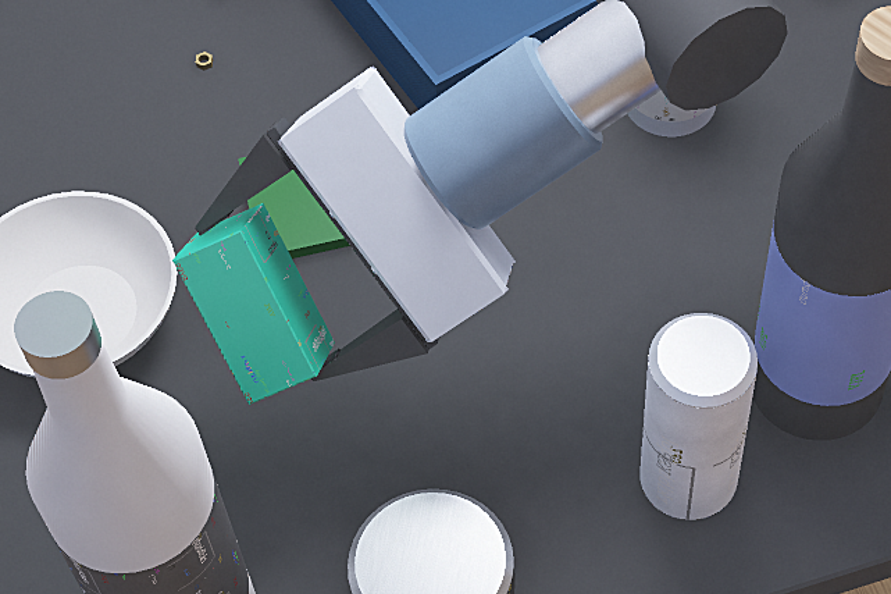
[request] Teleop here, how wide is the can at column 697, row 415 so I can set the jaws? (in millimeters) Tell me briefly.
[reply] That'd be about 50 mm.
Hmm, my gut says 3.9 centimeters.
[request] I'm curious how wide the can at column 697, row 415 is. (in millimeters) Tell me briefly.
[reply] Around 50 mm, I'd say.
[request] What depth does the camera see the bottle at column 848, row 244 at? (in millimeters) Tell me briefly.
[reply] Somewhere near 892 mm.
